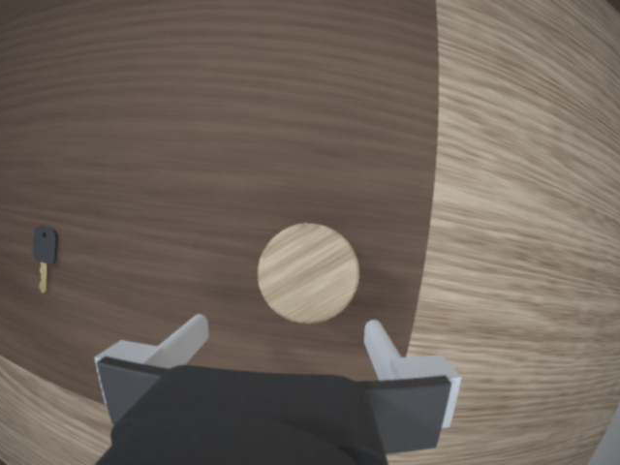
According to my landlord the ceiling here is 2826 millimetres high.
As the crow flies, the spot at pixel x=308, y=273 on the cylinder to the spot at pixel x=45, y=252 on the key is 189 millimetres.
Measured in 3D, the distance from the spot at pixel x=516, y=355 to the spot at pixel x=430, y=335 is 83 millimetres.
